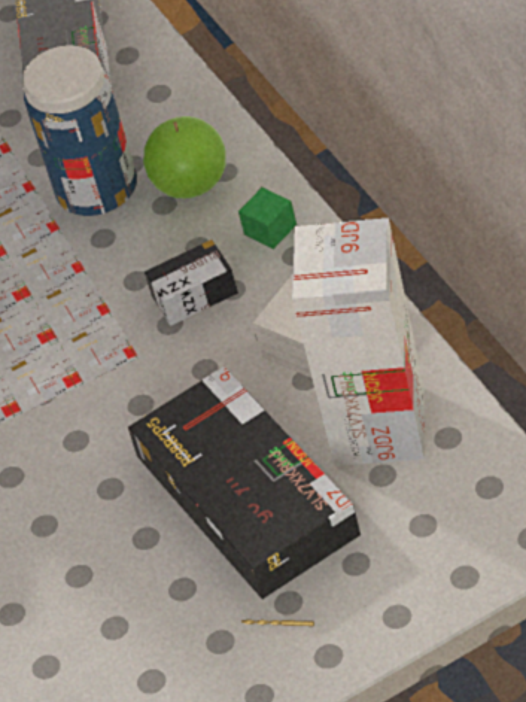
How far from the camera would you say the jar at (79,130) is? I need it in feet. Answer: Approximately 8.2 ft.
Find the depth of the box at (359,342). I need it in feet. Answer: Somewhere near 7.4 ft.
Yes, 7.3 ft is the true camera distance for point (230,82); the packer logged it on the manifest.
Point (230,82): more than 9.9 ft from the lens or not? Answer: No.
